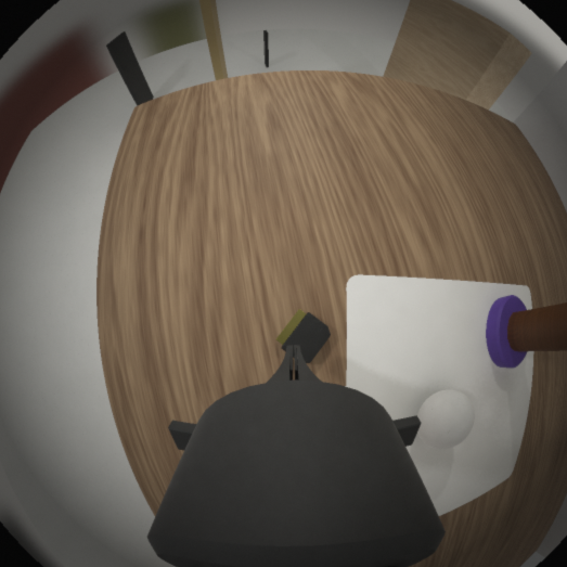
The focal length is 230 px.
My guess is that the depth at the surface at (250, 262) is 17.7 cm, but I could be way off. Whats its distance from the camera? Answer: roughly 20.6 cm
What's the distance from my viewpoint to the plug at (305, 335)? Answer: roughly 18.1 cm
